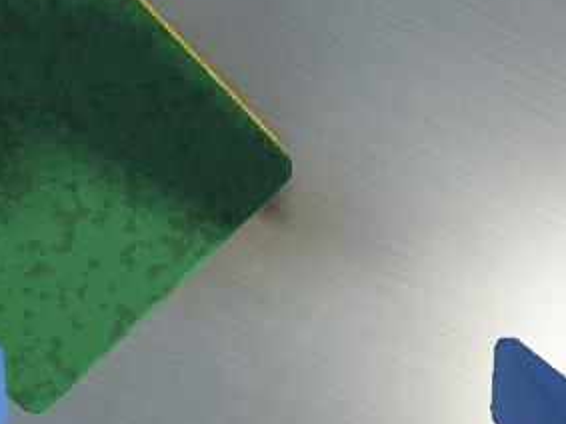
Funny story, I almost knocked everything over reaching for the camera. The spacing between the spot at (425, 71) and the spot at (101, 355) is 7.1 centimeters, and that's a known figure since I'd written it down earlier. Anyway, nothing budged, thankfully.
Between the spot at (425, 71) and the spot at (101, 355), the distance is 7.1 centimeters.
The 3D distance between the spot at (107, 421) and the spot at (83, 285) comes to 4.4 centimeters.
